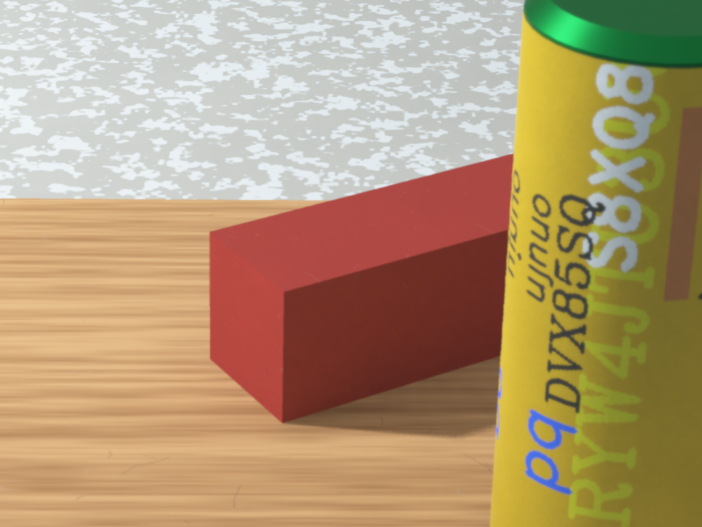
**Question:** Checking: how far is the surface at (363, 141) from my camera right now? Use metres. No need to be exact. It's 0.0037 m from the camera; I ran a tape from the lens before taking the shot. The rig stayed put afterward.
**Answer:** That 0.0037 m doesn't fit this picture. I'd estimate 0.71 m.

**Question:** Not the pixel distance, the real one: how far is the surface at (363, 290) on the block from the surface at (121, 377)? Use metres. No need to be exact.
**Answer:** approx. 0.07 m

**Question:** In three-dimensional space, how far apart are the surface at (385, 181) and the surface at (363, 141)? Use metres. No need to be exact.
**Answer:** approx. 0.03 m

